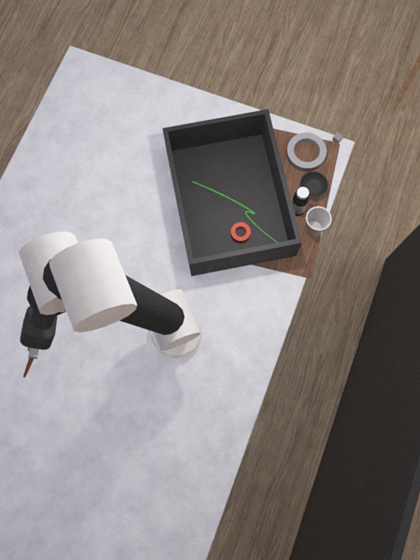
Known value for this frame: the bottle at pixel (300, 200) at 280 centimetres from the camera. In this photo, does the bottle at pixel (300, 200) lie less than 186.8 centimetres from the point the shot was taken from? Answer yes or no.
no
